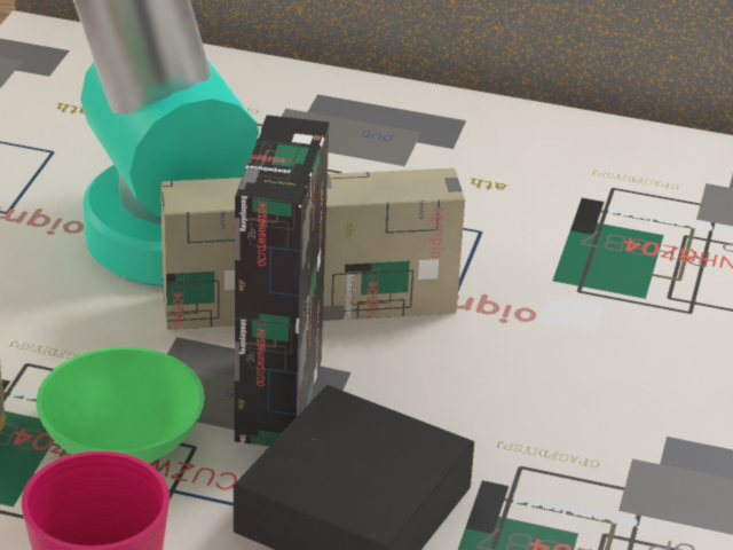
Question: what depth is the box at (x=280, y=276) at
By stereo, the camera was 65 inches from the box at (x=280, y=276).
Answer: 65 inches

